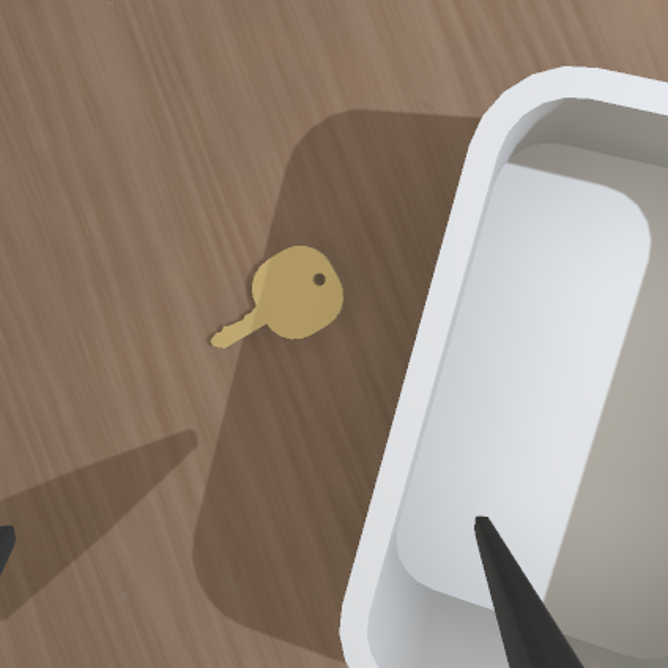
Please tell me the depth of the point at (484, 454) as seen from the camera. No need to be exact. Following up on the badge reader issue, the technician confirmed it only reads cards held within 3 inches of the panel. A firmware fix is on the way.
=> That's 9 inches.
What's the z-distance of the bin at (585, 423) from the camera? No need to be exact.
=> It's about 9 inches away.
